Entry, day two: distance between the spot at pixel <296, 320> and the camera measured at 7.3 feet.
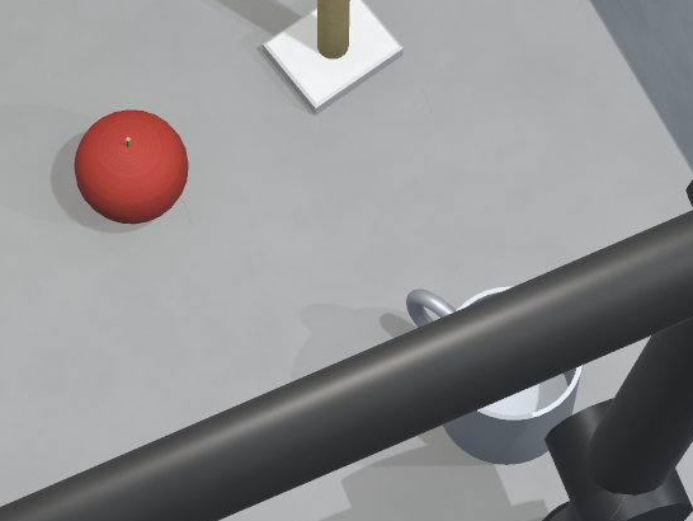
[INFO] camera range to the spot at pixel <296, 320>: 7.3 feet.
